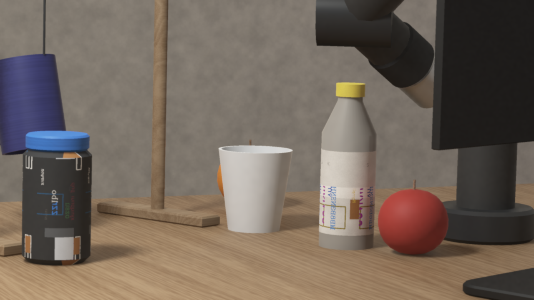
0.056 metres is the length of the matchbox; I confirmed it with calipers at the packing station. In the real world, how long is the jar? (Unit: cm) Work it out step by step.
Depth ≈ 171.7 cm
Edge pixels: (56, 265), (57, 131)
Size in the image = sqrt((57 - 56)^2 + (265 - 131)^2) = 134 px
Focal length ≈ 1810 px
Actual size = depth * size in the image / focal length = 171.7 * 134 / 1810 = 12.7 cm
